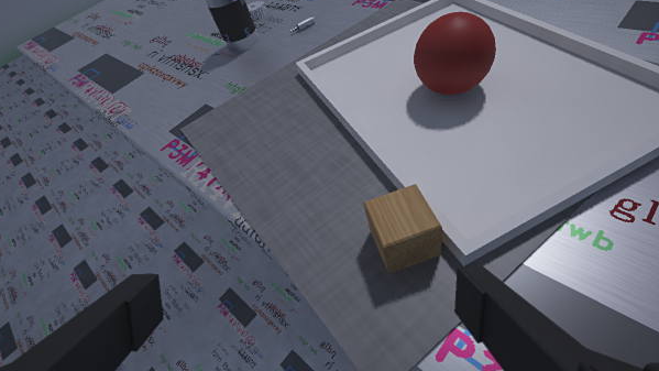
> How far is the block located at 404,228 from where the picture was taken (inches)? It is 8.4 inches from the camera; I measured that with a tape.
8.4 inches
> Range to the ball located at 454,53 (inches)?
approximately 11.3 inches
